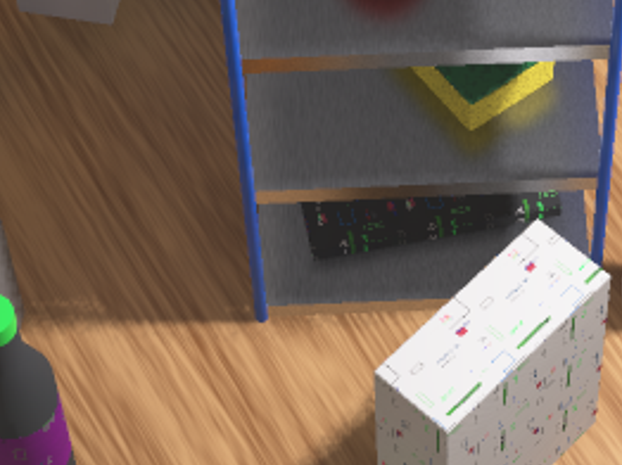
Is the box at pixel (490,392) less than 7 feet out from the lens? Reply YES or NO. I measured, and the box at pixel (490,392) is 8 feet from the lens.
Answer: NO
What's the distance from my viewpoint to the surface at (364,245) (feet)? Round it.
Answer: 9
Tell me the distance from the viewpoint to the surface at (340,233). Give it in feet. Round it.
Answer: 9
